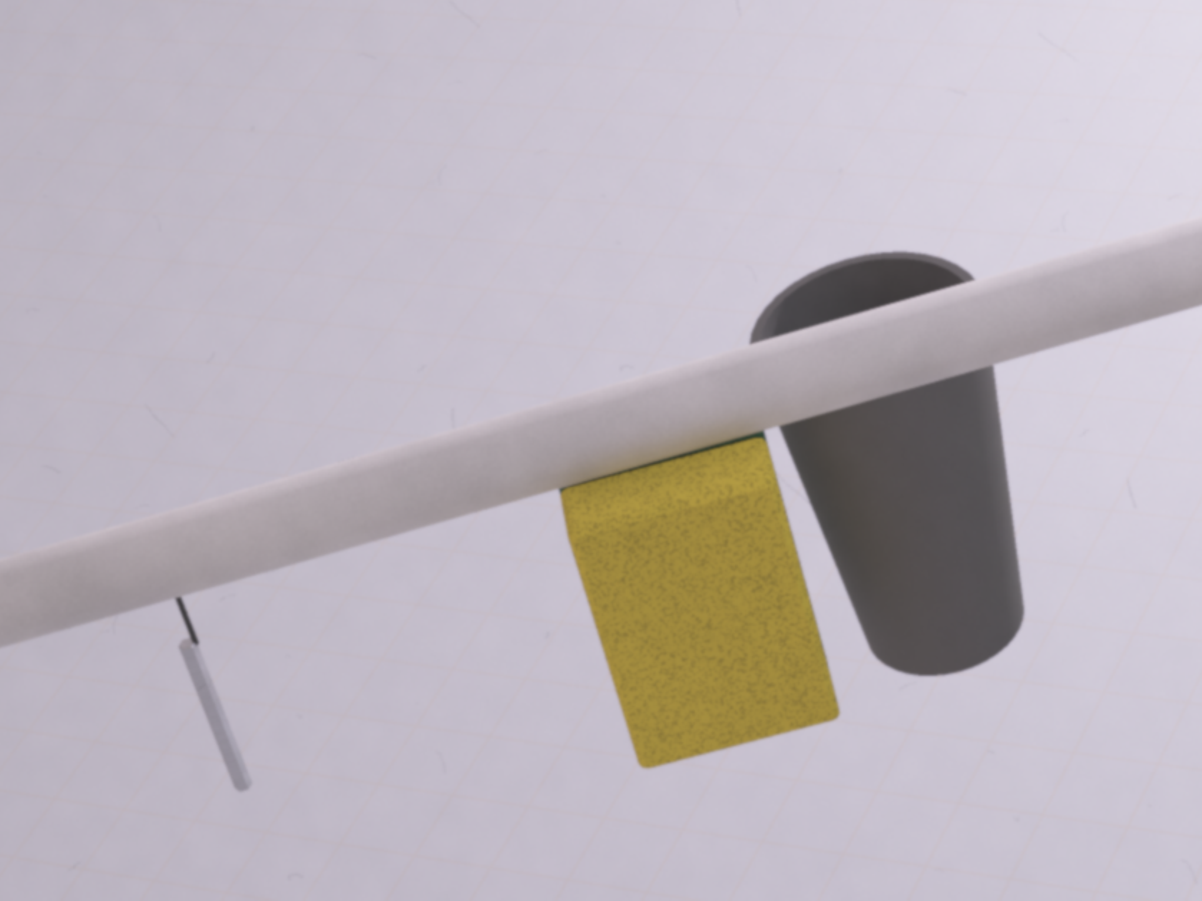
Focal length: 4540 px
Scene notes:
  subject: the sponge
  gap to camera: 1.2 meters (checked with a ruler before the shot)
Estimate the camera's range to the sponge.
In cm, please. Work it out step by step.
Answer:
Depth = 120.0 cm (given)
So the depth is 120.0 cm.
